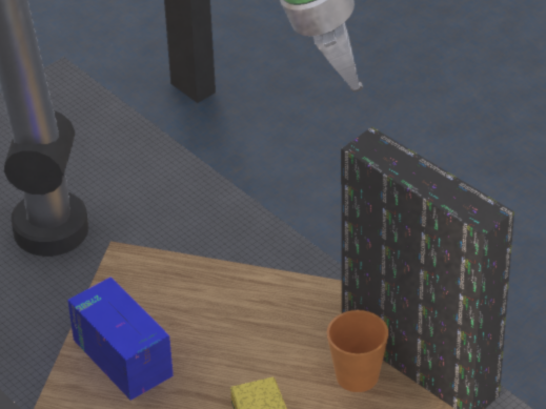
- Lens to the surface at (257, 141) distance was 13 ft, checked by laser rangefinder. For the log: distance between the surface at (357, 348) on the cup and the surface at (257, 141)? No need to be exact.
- I get 5 ft.
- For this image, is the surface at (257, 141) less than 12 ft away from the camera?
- nope
